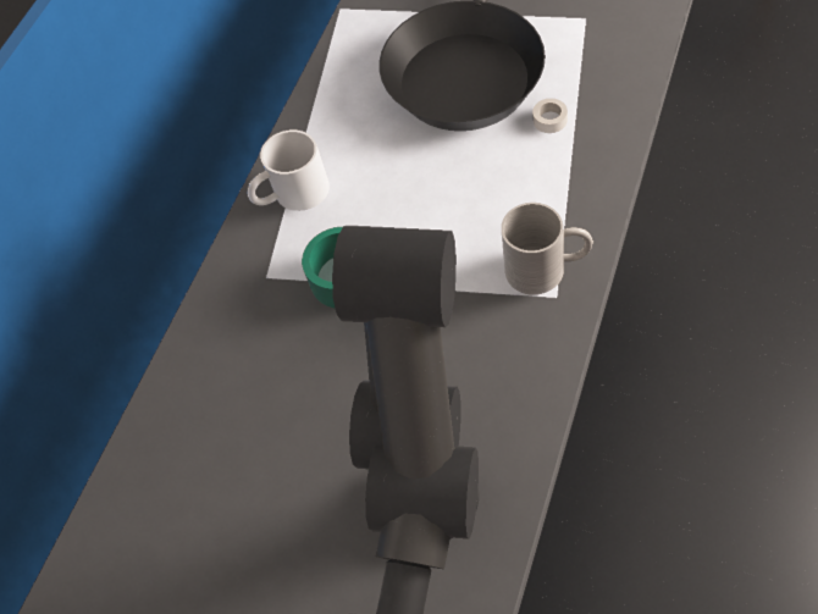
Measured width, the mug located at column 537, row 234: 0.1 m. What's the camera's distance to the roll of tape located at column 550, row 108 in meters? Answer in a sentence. The depth is 1.4 m.
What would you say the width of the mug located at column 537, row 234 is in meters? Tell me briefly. Using the given value, 0.1 m.
